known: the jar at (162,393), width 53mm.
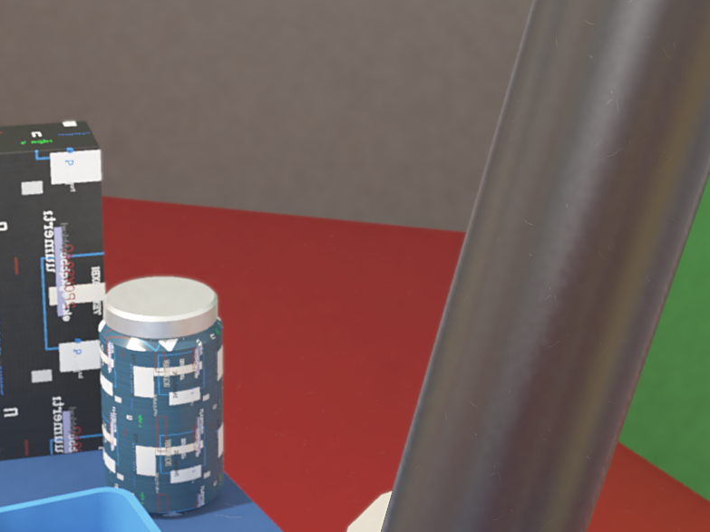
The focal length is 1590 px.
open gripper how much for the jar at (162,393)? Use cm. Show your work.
Actual size ≈ 5.3 cm, as given
Answer: 5.3 cm
